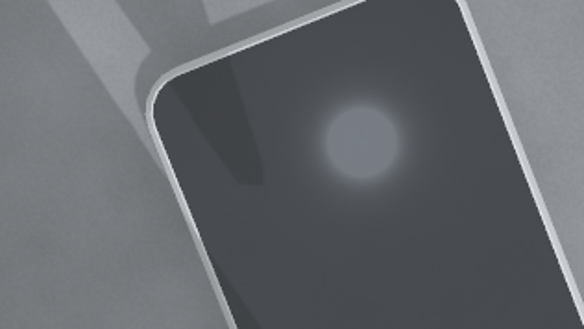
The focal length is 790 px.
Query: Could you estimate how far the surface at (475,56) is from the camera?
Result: 6.5 inches
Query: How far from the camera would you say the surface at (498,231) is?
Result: 6.6 inches
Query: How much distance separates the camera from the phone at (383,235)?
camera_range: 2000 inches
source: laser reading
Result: 2000 inches can't be right. It looks like about 6.7 inches.
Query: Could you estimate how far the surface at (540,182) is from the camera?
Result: 6.9 inches
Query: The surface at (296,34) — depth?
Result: 6.5 inches
